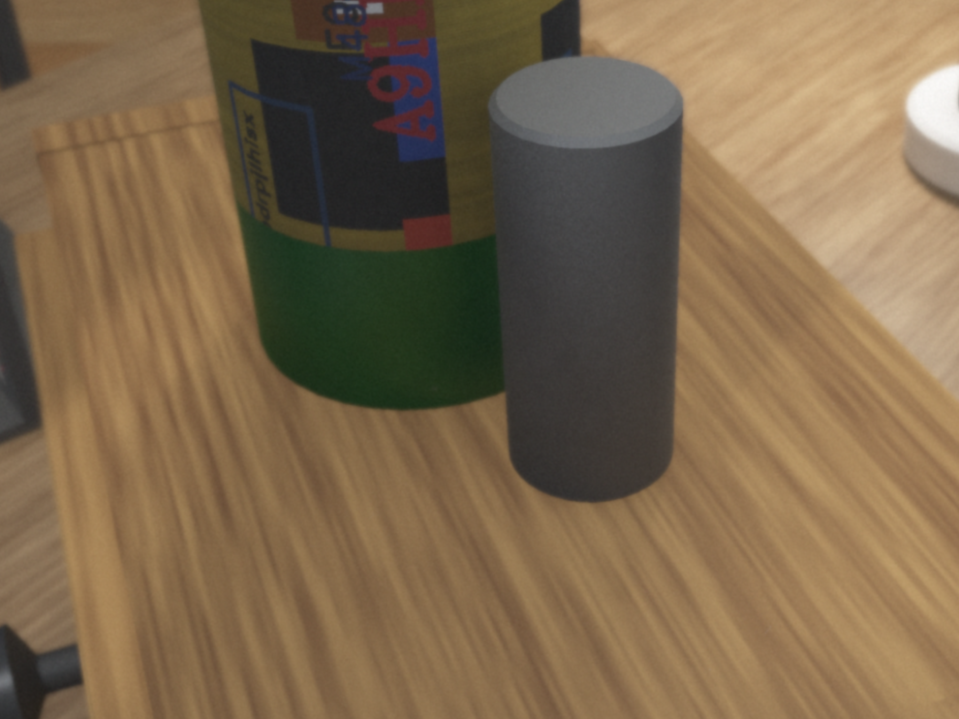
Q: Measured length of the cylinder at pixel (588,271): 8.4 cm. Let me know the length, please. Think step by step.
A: Actual size ≈ 8.4 cm (your figure)
There's nothing to calculate: the length is 8.4 cm.
